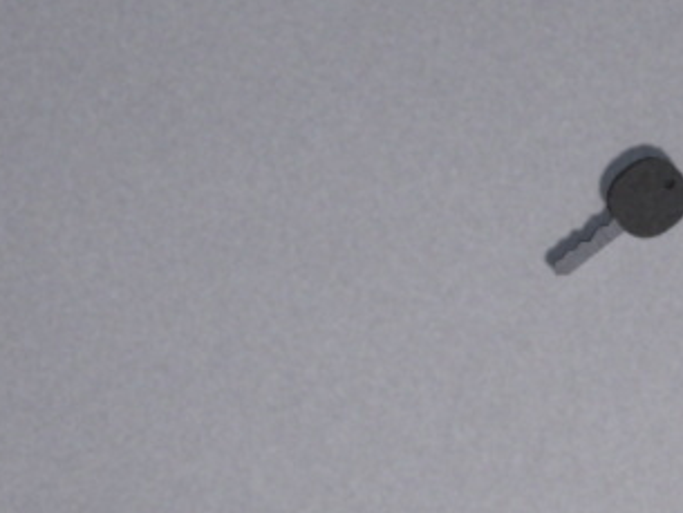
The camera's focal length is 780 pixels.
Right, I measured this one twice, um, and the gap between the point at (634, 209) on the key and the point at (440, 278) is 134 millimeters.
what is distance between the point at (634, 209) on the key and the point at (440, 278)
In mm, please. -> 134 millimeters
